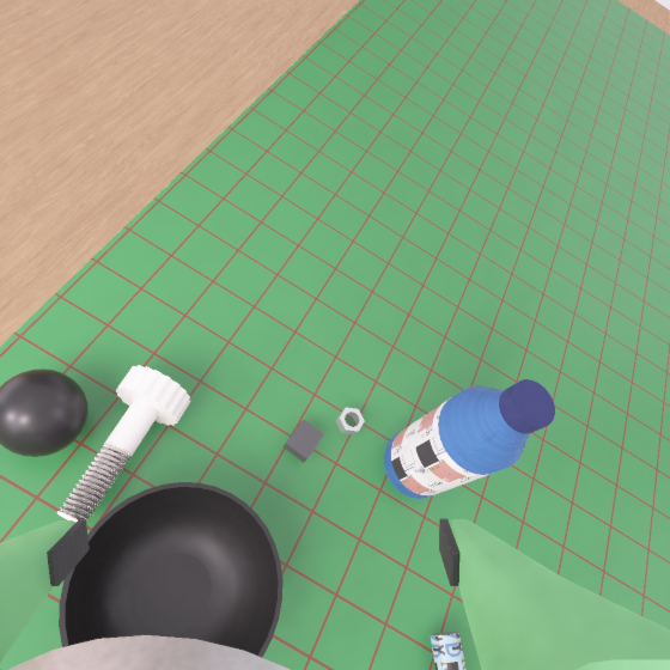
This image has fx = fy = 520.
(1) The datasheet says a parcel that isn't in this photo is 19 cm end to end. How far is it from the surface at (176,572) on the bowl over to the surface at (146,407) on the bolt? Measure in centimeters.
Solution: Roughly 11.1 cm.
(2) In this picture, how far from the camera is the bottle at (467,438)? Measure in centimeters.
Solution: Roughly 32.9 cm.
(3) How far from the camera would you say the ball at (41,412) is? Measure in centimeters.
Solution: Roughly 31.5 cm.
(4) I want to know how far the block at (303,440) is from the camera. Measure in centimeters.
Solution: Roughly 40.4 cm.
